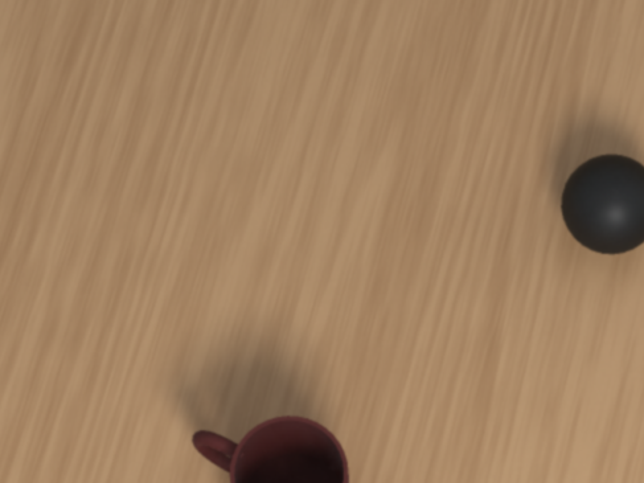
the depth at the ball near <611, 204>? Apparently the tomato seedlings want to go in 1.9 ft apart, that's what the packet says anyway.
5.2 ft
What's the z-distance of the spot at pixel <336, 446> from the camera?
4.9 ft
